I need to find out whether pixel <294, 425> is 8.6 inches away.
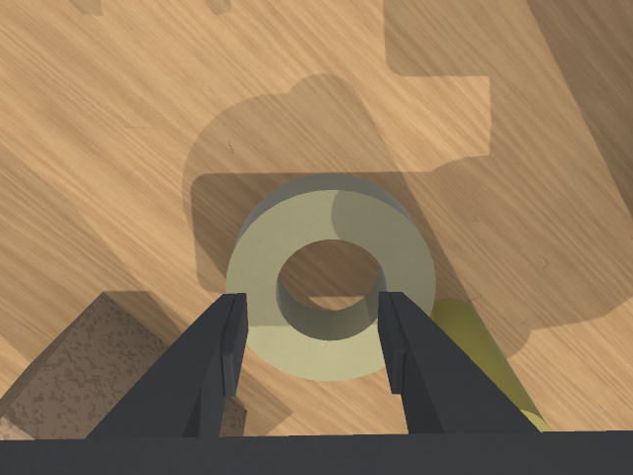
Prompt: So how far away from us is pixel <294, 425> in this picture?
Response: It's roughly 7.7 inches from the lens.

